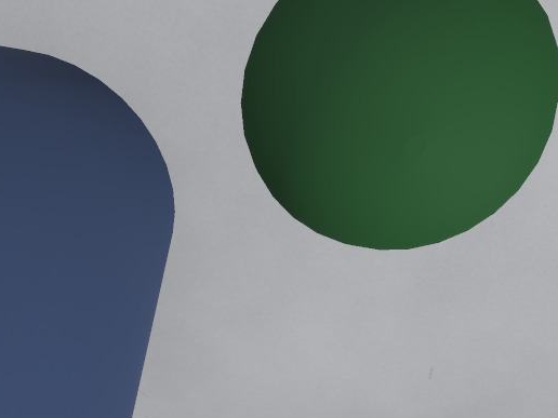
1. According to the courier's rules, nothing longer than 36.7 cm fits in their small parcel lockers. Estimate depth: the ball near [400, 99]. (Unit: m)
It's 0.047 metres away.
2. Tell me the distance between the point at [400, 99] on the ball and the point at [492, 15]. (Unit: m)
Around 0.013 metres, point to point.
